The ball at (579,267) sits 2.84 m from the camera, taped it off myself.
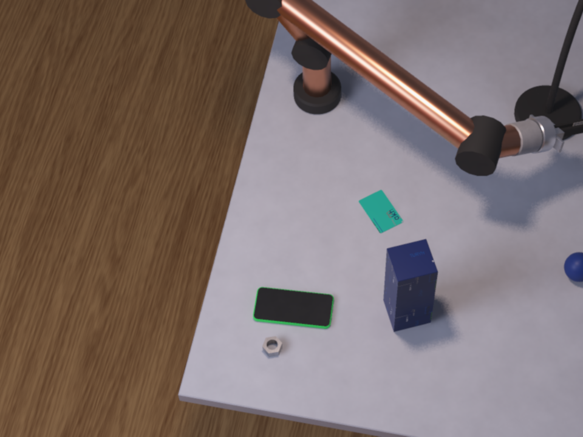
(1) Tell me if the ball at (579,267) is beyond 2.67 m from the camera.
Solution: yes
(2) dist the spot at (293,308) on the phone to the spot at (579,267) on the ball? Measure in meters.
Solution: 0.64
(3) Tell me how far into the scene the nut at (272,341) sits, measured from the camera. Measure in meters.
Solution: 2.83
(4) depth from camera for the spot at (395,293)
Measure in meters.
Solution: 2.7
